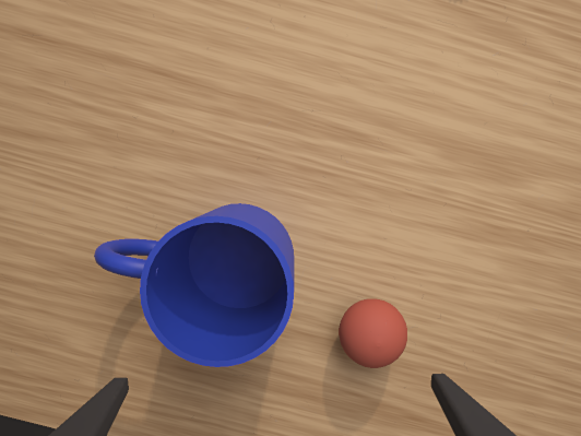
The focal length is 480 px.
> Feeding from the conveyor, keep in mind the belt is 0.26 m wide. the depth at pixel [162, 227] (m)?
0.319 m
